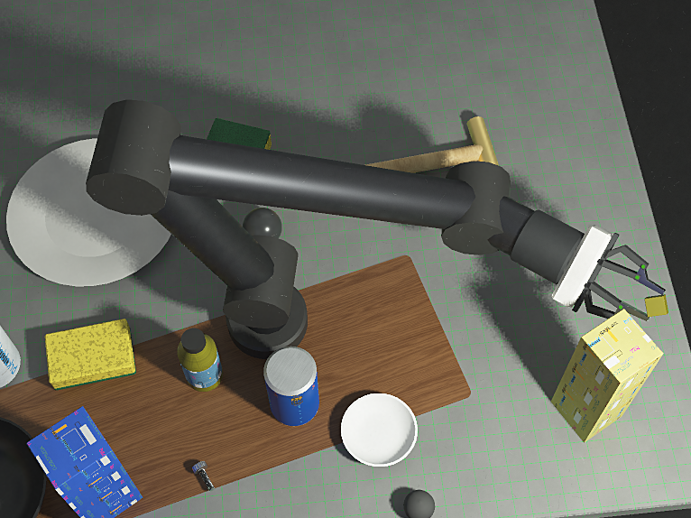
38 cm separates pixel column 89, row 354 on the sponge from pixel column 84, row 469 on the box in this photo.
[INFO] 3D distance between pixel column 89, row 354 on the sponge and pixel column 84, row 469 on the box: 38 cm.
